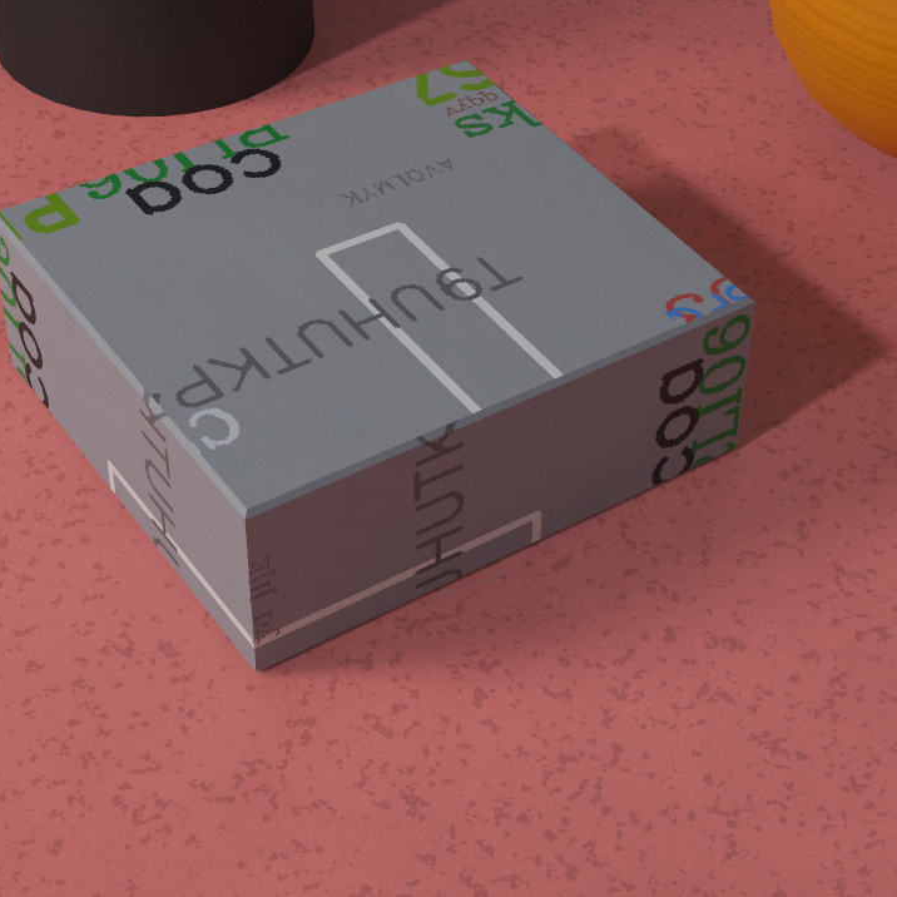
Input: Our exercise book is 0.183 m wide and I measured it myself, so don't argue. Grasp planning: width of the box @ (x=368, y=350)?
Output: The width across the box @ (x=368, y=350) works out to 0.089 m.
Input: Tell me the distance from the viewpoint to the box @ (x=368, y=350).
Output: The box @ (x=368, y=350) is at a depth of 0.298 m.
